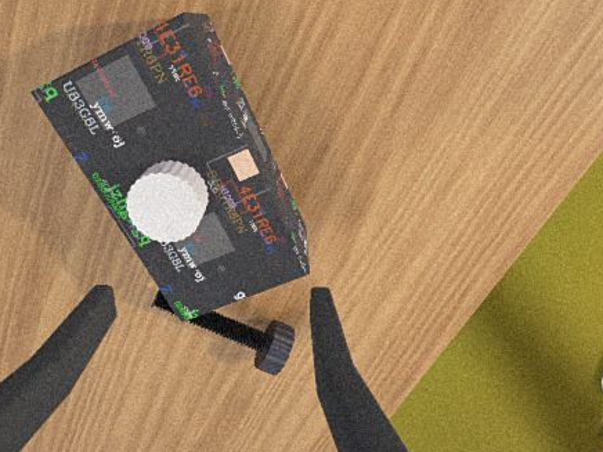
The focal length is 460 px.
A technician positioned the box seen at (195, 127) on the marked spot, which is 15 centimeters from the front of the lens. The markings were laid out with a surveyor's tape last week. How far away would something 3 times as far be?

It works out to 45 centimeters.

